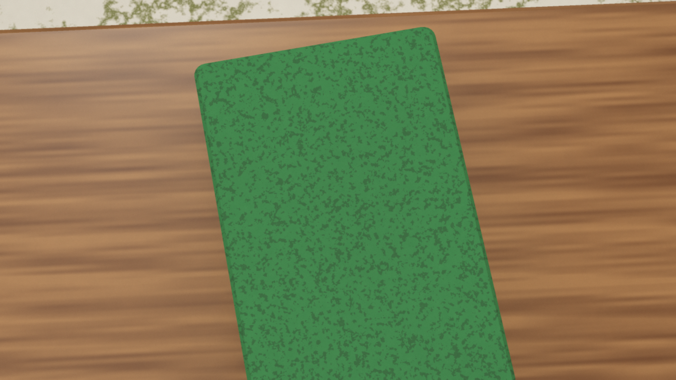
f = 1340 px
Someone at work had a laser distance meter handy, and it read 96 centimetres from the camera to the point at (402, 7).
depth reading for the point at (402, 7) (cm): 96
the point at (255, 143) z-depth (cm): 24.5
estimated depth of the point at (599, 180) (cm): 26.3
